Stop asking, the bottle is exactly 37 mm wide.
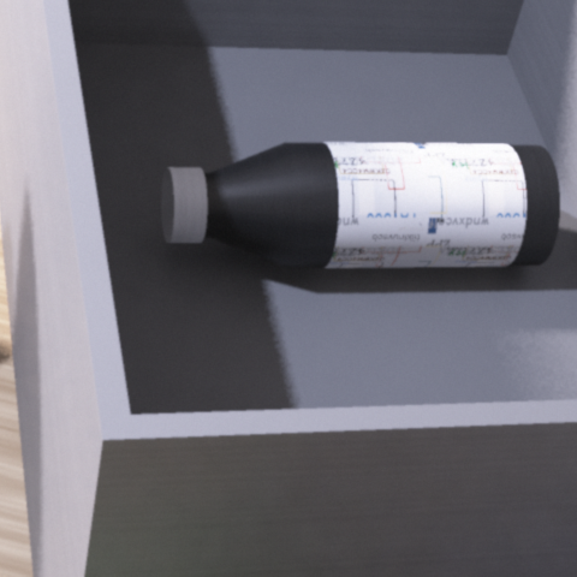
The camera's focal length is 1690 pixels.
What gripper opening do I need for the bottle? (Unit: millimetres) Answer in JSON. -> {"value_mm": 37}
